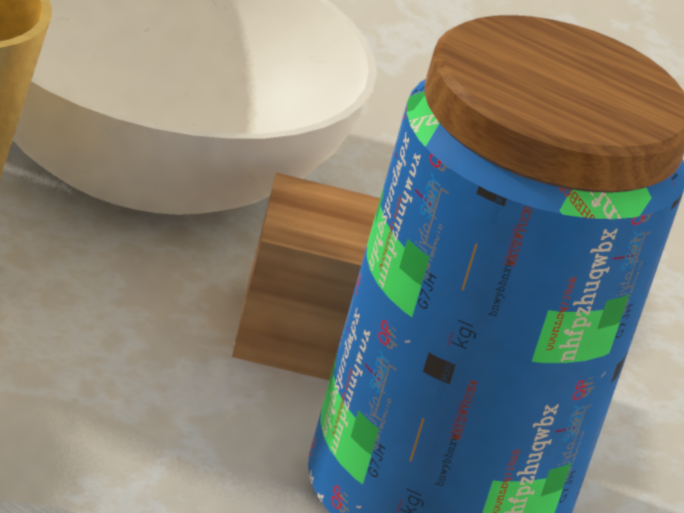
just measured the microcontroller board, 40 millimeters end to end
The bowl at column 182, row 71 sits 1005 millimeters from the camera.
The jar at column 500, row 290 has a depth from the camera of 747 millimeters.
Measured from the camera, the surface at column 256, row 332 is 872 millimeters away.
